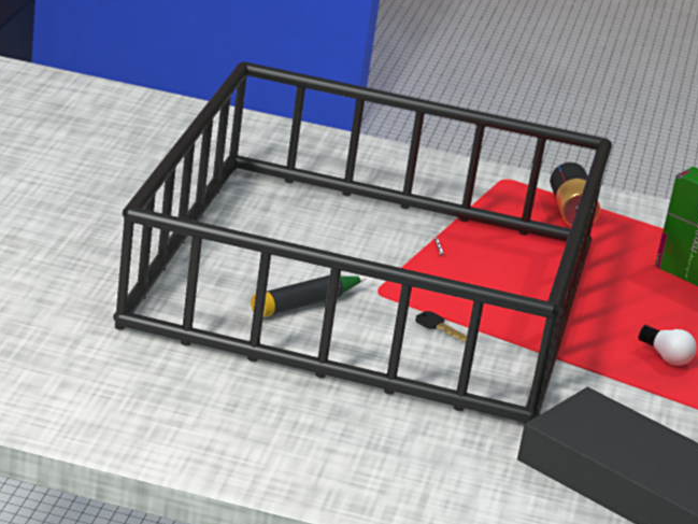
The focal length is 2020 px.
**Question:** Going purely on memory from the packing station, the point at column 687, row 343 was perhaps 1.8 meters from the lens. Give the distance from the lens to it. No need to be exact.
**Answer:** About 1.5 meters

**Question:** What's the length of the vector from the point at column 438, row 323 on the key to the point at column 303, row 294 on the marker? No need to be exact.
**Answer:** About 0.1 meters

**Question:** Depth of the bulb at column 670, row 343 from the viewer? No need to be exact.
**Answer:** About 1.5 meters

